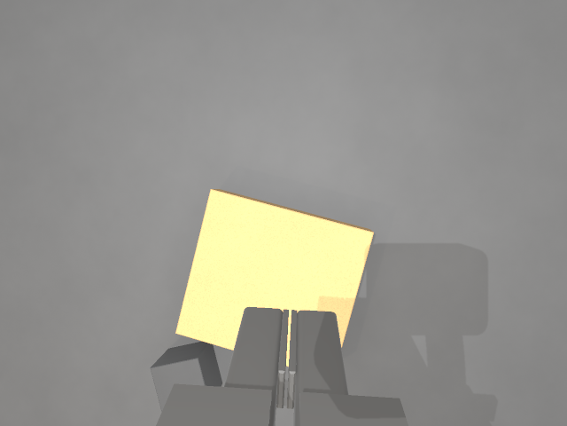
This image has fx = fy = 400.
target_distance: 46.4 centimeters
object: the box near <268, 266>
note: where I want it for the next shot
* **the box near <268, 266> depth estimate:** 34.1 centimeters
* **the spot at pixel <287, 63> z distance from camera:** 35.9 centimeters
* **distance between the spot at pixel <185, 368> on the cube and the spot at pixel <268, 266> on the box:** 11 centimeters
